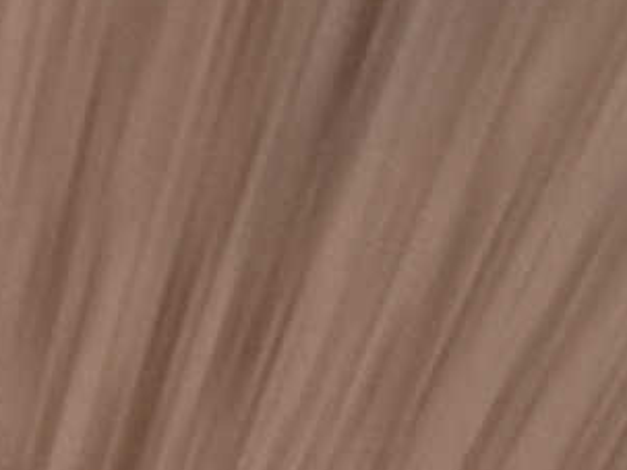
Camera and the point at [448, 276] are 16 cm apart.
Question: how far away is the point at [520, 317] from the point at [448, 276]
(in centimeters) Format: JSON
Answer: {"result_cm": 2}

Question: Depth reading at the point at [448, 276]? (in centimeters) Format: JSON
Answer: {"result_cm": 16}

